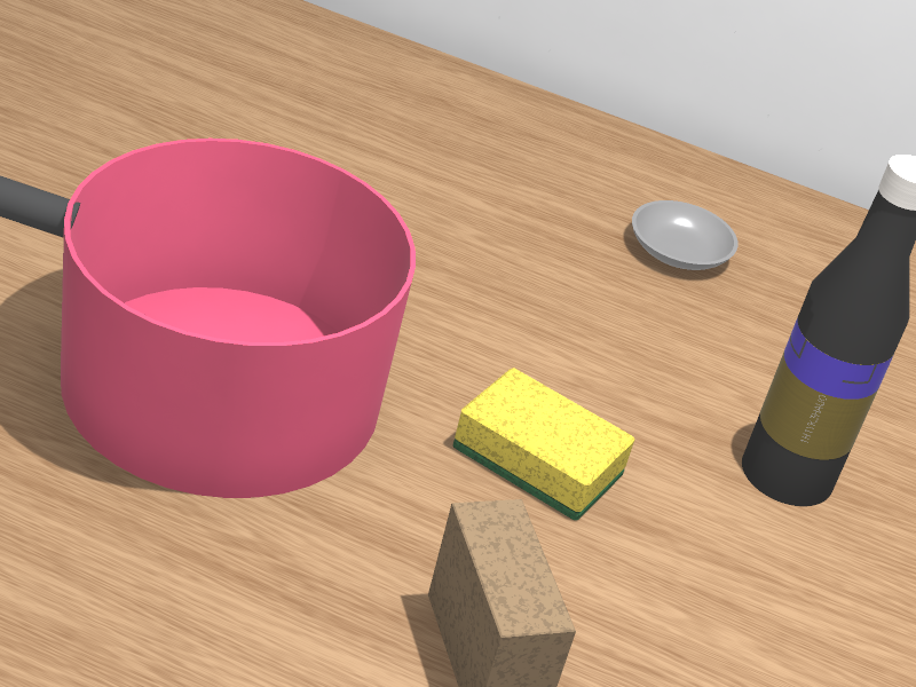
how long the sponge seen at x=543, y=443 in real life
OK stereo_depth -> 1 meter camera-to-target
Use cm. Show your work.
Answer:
Distance from the camera = 100.0 cm, as given
Edge pixels: (473, 399), (613, 484)
Apparent span = √((613 − 473)² + (484 − 399)²) = 164 px
Focal length ≈ 1700 px
True span = distance from the camera × apparent span / focal length = 100.0 × 164 / 1700 = 9.6 cm
